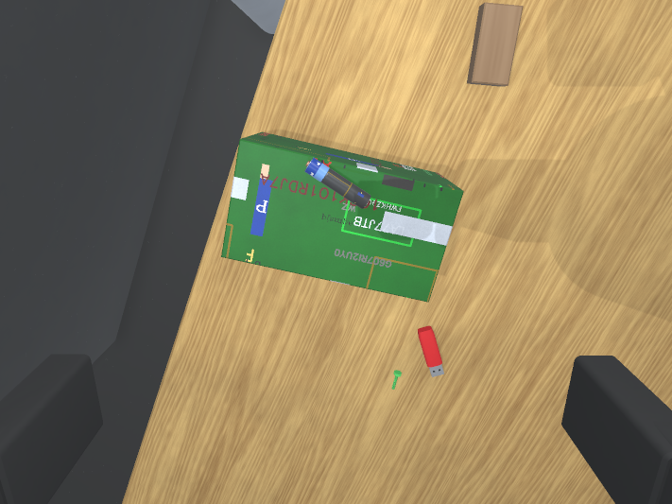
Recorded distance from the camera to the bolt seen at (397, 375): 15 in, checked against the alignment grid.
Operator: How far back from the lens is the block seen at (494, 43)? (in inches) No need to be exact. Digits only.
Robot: 12
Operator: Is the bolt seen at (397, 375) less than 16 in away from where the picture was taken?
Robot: yes
